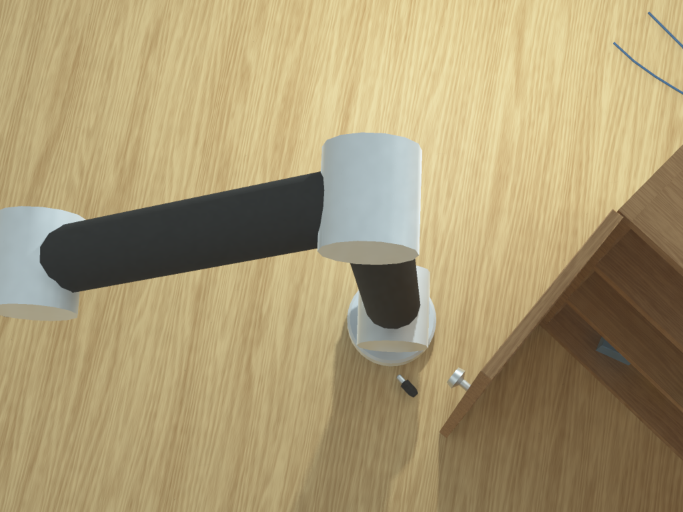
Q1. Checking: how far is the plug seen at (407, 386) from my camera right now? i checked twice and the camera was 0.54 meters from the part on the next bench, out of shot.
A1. Approx. 1.9 meters

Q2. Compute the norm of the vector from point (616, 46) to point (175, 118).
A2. Approx. 0.7 meters

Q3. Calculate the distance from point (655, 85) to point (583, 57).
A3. Approx. 0.12 meters

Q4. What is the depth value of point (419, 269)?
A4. Approx. 1.8 meters

